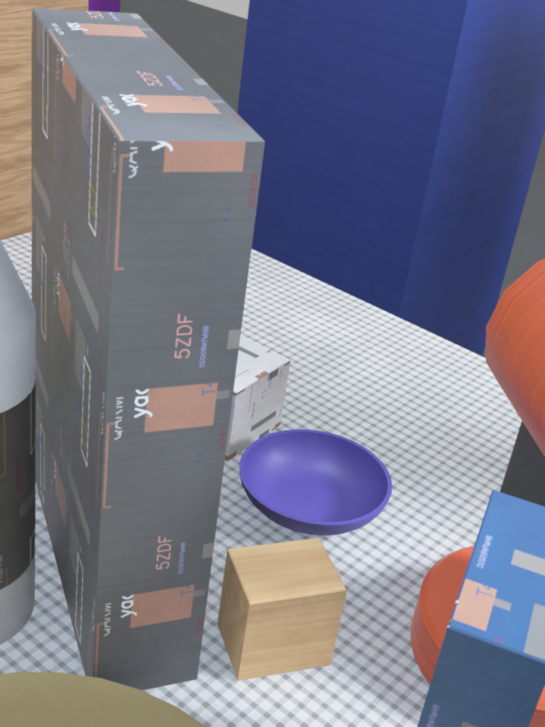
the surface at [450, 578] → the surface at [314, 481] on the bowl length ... 14.2 cm
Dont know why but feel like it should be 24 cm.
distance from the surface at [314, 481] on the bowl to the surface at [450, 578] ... 14.2 cm
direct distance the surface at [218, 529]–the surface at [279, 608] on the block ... 13.2 cm
